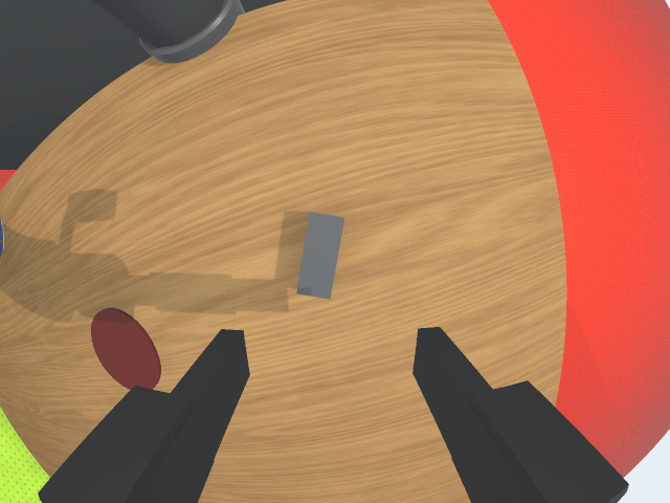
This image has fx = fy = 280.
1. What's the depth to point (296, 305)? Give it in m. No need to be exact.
Approximately 0.2 metres.
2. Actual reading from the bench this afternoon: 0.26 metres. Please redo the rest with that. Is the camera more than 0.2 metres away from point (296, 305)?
yes
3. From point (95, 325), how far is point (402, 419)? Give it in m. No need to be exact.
0.4 metres
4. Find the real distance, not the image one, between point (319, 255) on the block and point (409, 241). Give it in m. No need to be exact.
Straight line: 0.09 metres.
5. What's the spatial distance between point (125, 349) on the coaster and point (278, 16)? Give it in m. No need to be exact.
It comes to 0.42 metres.
